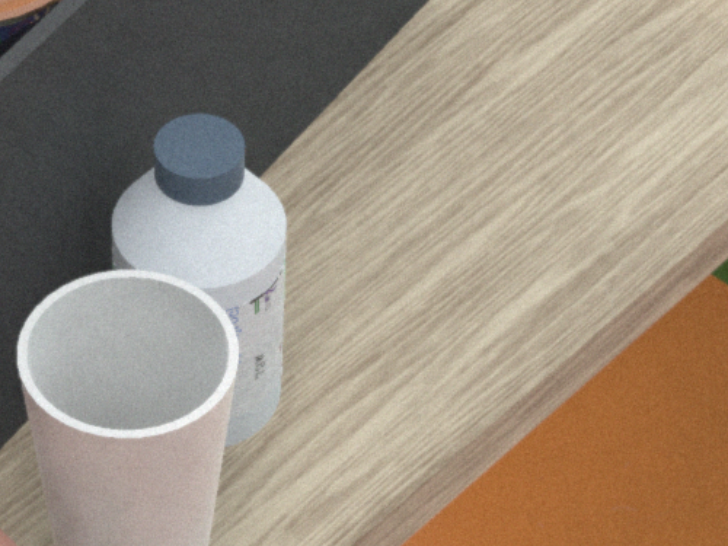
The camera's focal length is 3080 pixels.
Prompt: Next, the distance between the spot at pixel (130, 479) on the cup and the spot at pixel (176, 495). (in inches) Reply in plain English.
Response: The vector from the spot at pixel (130, 479) on the cup to the spot at pixel (176, 495) has a length of 0.8 inches.

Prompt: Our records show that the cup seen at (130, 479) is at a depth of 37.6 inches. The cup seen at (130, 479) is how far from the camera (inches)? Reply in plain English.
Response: In camera coordinates, the cup seen at (130, 479) has a depth of 37.6 inches.

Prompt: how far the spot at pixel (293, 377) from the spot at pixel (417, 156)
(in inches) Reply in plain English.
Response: A straight line from the spot at pixel (293, 377) to the spot at pixel (417, 156) would be 4.8 inches long.

